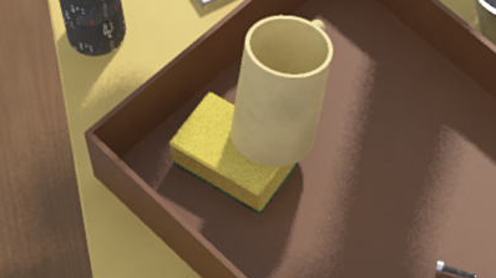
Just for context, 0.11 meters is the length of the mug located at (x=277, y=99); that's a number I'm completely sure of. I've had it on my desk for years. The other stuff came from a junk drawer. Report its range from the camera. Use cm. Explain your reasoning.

Actual span ≈ 11.0 cm (as stated)
Endpoints: (268, 164), (294, 18)
Span in the image = sqrt((294 - 268)^2 + (164 - 18)^2) = 148 px
Focal length ≈ 2040 px
Depth = focal length * actual span / span in the image = 2040 * 11.0 / 148 = 151.6 cm
